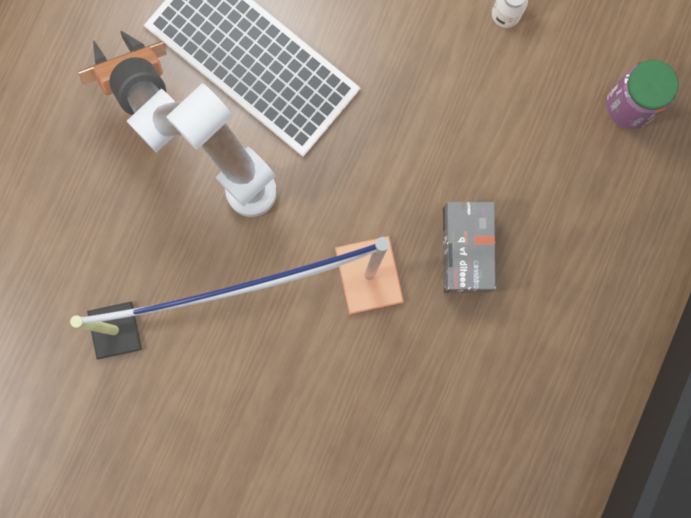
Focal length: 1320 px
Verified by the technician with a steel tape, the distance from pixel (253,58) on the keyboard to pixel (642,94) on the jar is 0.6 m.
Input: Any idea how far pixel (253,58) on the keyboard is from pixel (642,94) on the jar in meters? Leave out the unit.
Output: 0.6
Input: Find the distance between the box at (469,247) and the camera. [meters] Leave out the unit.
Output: 2
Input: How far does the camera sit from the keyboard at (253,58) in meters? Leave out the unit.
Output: 2.1
